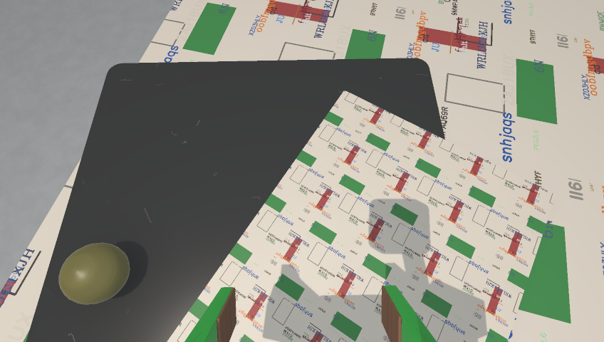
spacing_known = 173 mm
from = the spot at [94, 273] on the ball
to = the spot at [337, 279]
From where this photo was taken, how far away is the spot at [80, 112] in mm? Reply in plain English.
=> It's 1226 mm away.
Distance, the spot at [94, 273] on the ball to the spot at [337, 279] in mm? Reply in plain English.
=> Based on your figure, 173 mm.
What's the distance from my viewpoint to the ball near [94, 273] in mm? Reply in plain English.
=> 202 mm from the camera.
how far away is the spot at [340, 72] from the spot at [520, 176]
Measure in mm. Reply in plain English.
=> Straight line: 195 mm.
